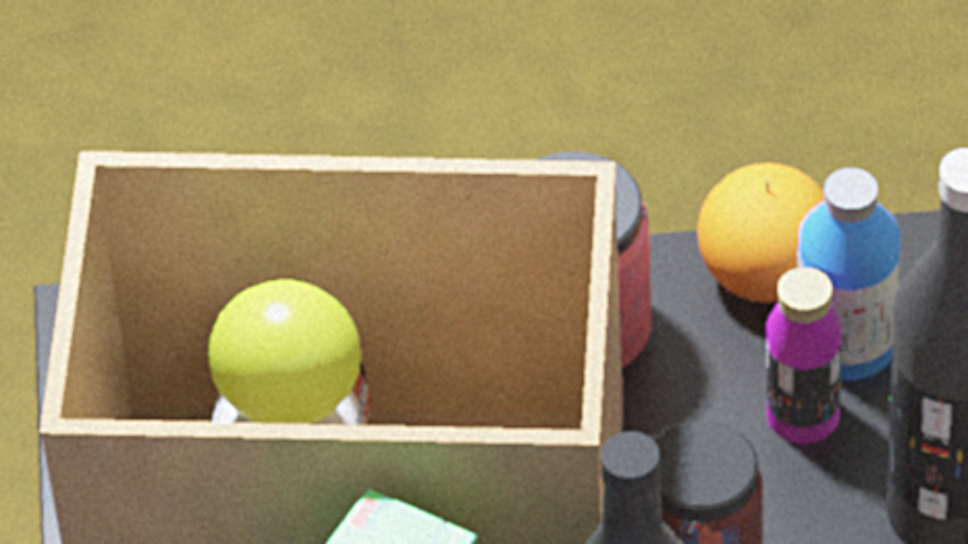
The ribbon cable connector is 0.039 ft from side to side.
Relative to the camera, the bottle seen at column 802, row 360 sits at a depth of 9.7 ft.
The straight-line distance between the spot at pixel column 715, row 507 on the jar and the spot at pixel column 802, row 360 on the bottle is 0.5 ft.
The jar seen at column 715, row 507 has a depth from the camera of 9.4 ft.
